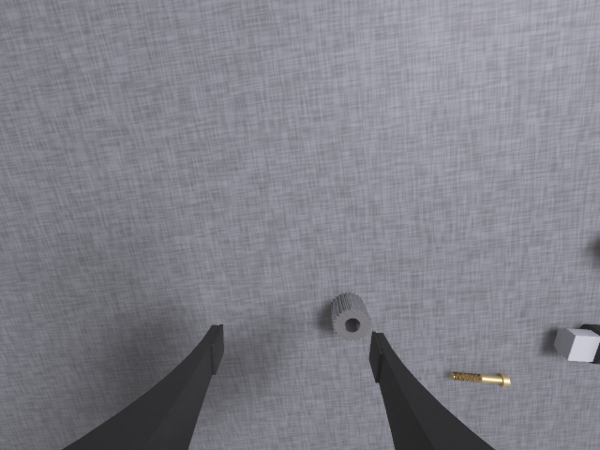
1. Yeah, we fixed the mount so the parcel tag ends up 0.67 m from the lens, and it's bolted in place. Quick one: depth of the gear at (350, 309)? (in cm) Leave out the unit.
20.1
